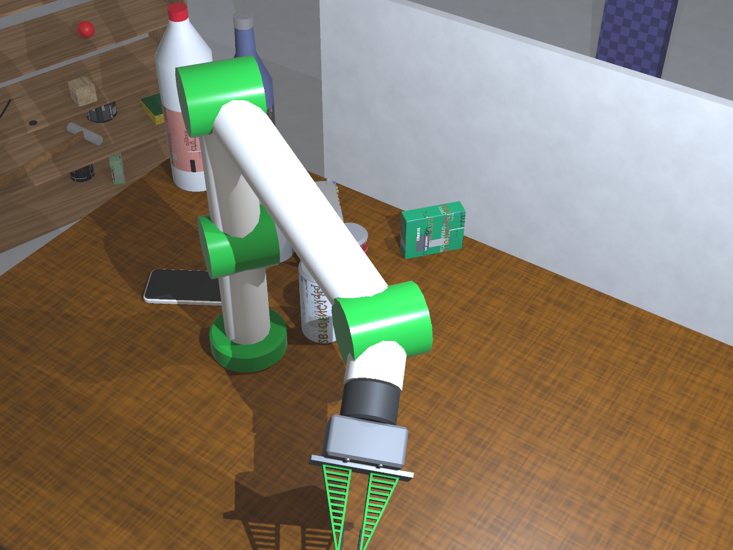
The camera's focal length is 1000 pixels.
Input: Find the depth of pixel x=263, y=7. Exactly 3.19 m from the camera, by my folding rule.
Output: 3.19 m
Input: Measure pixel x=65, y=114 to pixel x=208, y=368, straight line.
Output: 1.2 m
